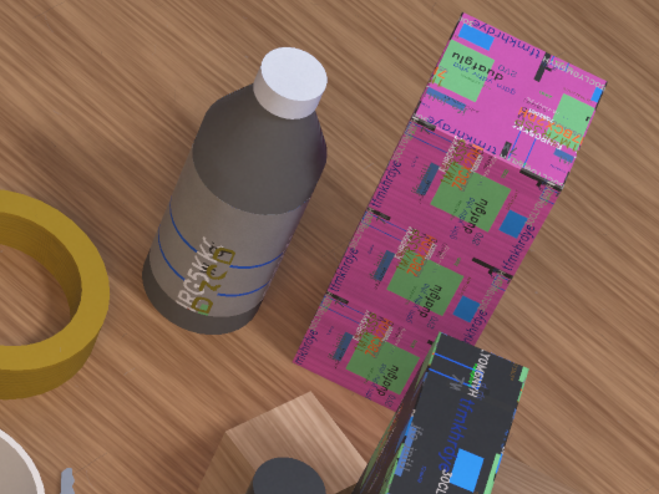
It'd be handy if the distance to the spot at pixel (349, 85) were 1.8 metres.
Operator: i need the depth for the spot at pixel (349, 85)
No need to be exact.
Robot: 1.7 metres
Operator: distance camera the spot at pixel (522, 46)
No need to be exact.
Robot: 1.5 metres
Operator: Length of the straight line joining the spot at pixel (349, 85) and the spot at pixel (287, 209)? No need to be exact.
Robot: 0.2 metres
